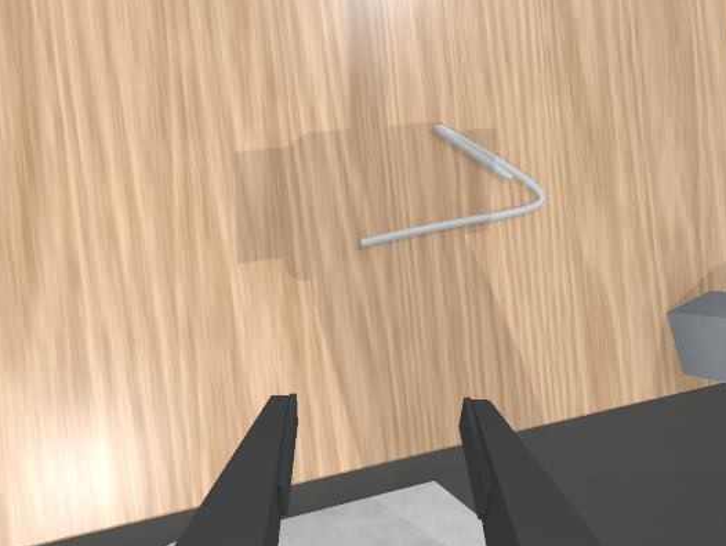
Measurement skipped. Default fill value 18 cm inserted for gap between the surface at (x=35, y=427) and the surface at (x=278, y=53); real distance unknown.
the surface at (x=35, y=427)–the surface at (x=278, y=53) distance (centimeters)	24.6
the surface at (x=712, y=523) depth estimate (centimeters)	139.1
